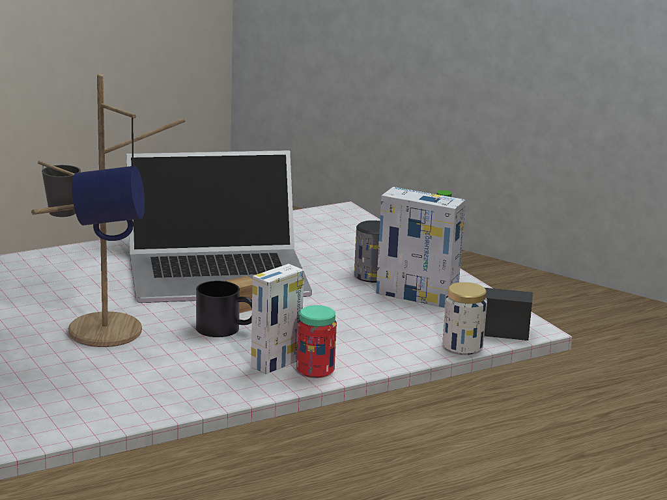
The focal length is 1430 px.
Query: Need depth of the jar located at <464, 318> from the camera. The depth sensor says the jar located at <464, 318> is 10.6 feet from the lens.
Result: 10.6 feet
